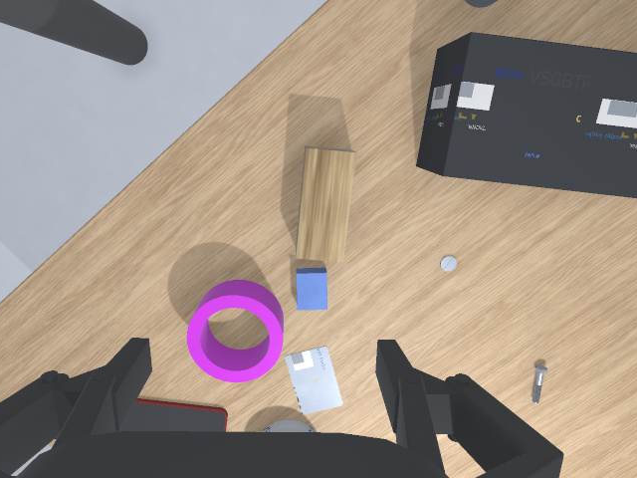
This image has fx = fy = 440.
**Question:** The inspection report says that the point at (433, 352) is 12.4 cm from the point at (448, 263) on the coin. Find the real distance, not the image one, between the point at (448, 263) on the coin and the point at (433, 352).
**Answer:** 12.4 cm

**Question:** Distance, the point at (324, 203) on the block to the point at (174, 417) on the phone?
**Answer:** approx. 36 cm

